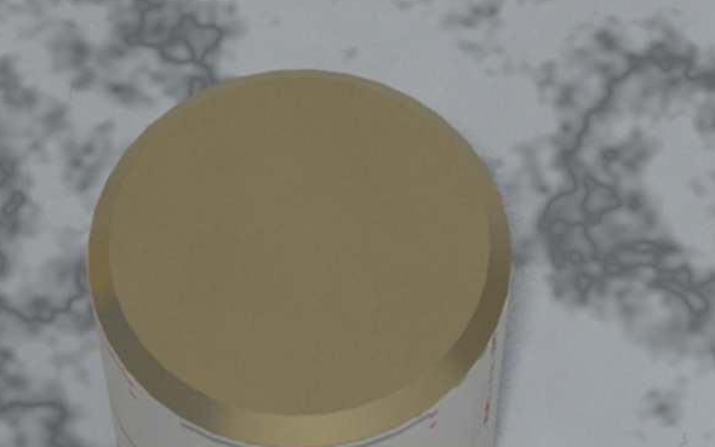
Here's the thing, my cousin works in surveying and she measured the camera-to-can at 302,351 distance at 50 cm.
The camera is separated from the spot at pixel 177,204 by 51.3 cm.
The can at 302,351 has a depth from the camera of 50 cm.
